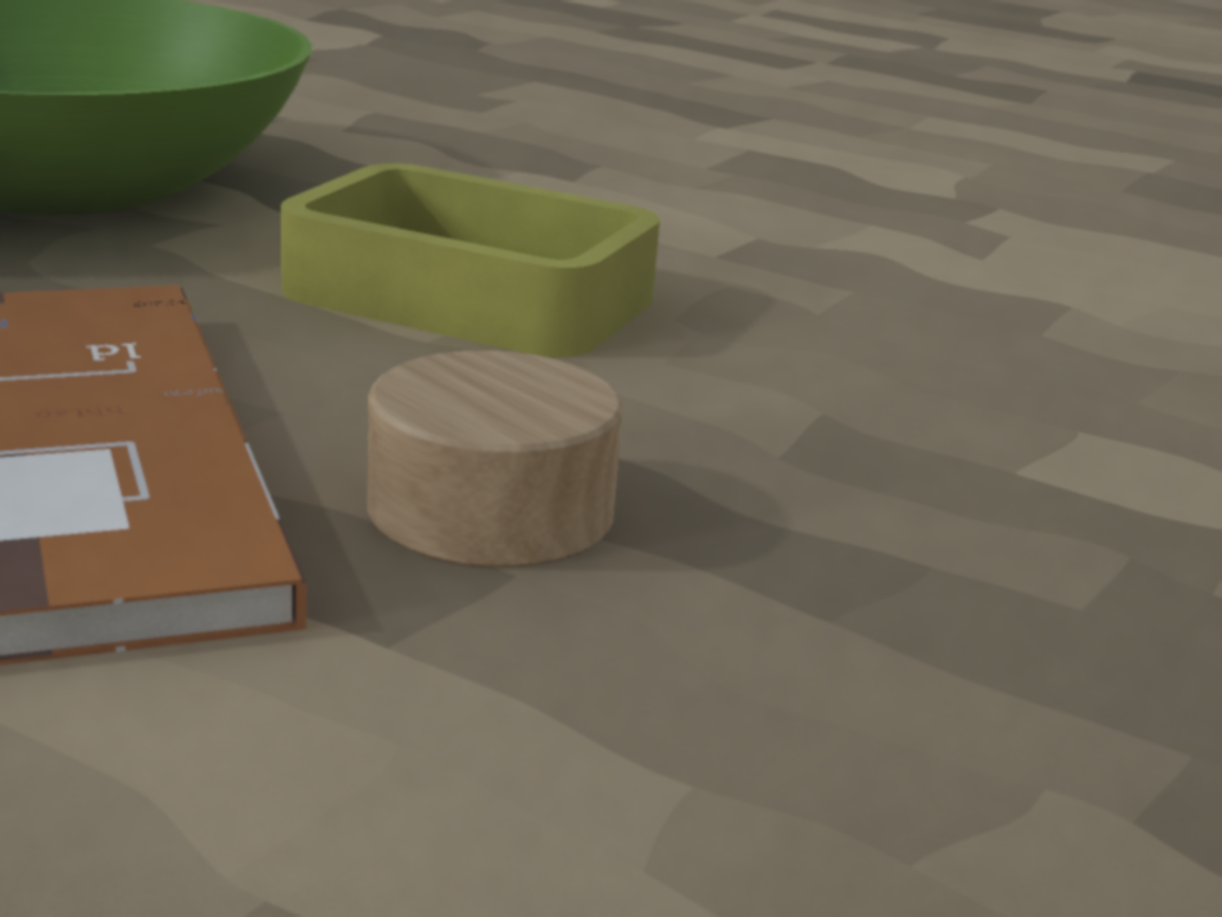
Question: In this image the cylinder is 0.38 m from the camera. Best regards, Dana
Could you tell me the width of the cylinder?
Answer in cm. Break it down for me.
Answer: Depth = 38.0 cm, as given
Opposite edges: (369, 450), (616, 467)
Apparent size = √((616 − 369)² + (467 − 450)²) = 248 px
Focal length ≈ 1690 px
Real size = depth × apparent size ÷ focal length = 38.0 × 248 ÷ 1690 = 5.6 cm
